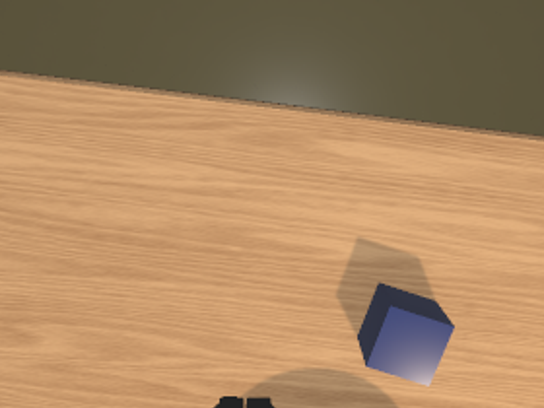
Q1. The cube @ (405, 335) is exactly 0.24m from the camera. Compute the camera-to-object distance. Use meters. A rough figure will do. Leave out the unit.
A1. 0.24

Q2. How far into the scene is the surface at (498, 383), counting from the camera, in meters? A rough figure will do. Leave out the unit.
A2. 0.28

